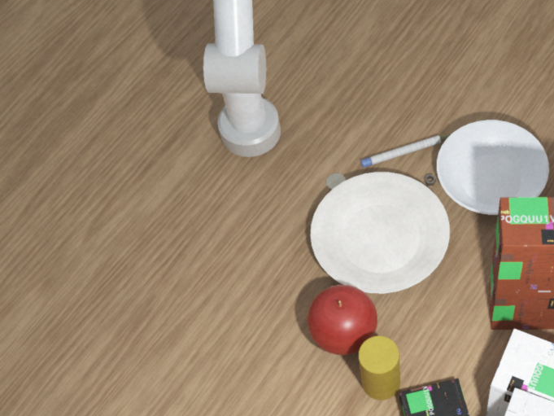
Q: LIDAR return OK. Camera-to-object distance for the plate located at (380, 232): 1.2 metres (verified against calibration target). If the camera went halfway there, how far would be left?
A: 0.6 metres.
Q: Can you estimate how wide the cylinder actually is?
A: 0.039 metres.
